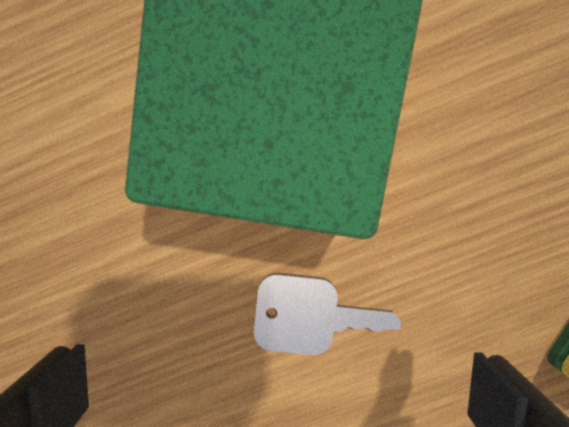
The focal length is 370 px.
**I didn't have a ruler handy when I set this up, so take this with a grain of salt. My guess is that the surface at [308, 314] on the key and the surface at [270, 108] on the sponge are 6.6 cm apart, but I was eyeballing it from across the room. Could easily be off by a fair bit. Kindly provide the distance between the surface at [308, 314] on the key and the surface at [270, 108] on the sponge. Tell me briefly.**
That's roughly 7.4 cm.

